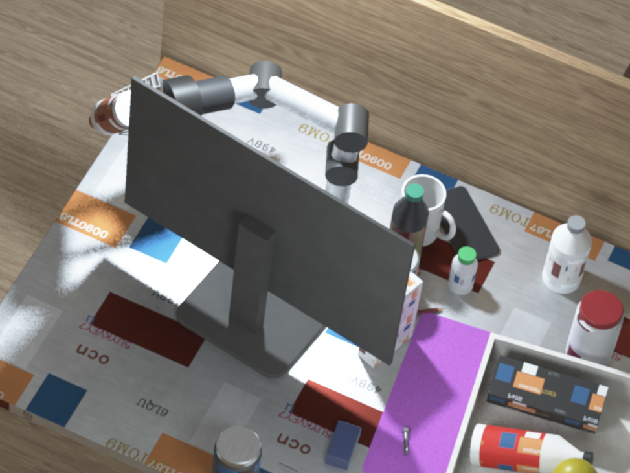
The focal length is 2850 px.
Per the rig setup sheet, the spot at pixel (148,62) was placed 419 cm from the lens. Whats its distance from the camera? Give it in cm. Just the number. 419
